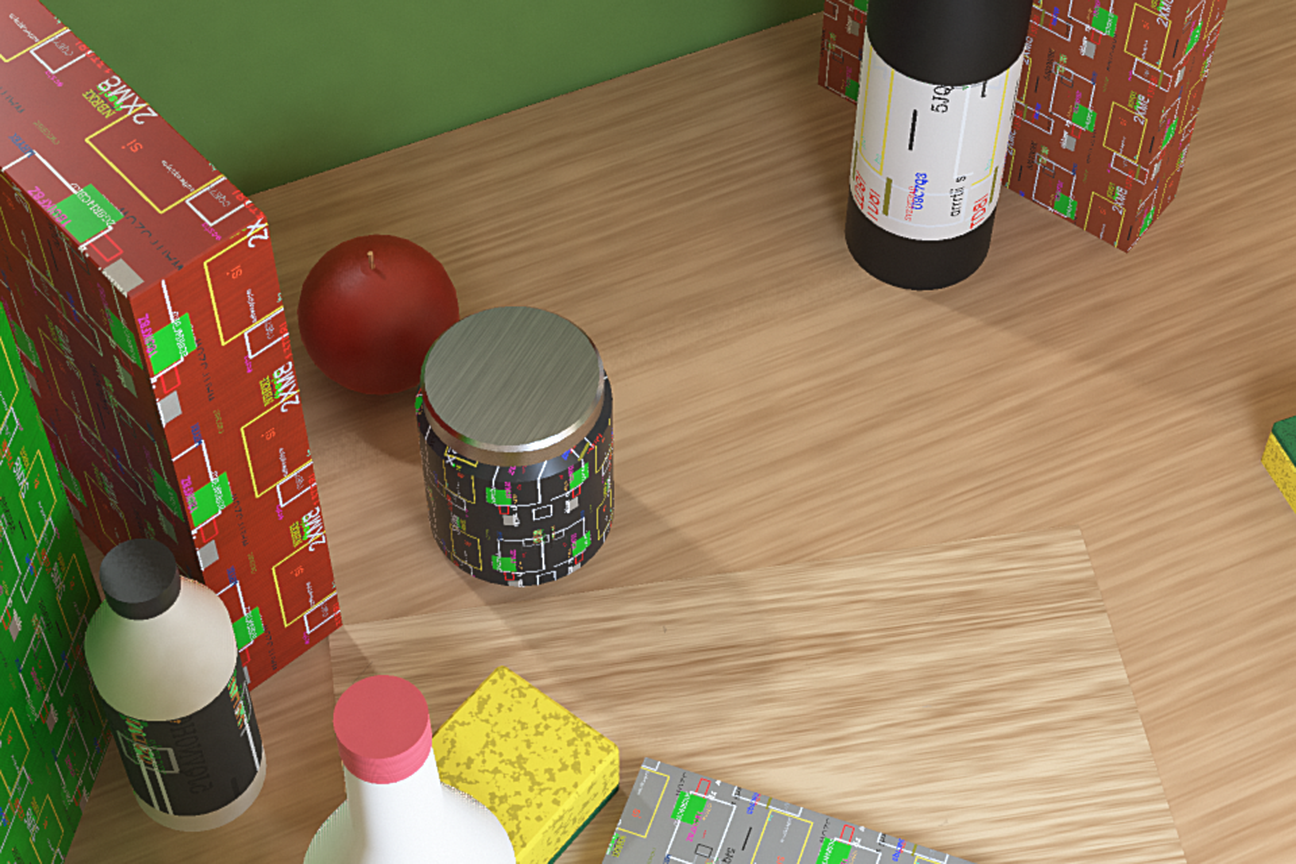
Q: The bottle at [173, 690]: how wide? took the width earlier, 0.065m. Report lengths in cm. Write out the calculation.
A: Real span ≈ 6.5 cm (given)
So the width is 6.5 cm.
